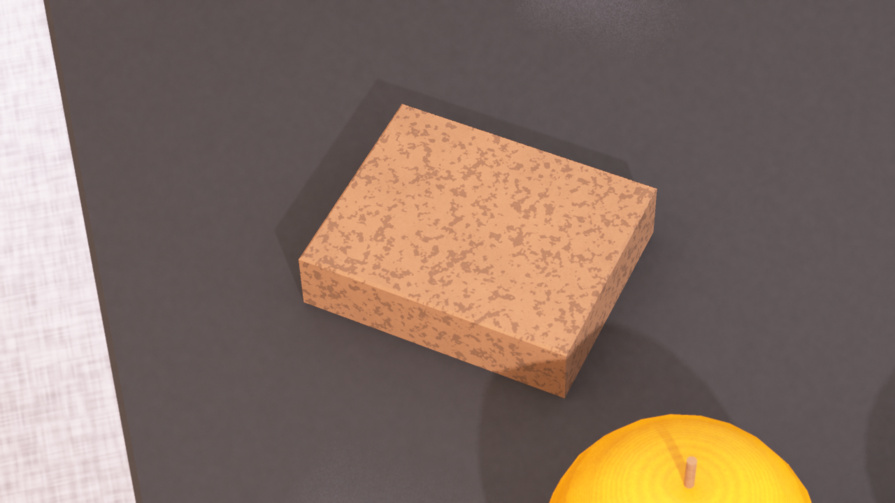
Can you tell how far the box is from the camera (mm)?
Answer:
615 mm
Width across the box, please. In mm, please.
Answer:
87 mm
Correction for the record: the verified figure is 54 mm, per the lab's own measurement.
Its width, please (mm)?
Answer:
54 mm
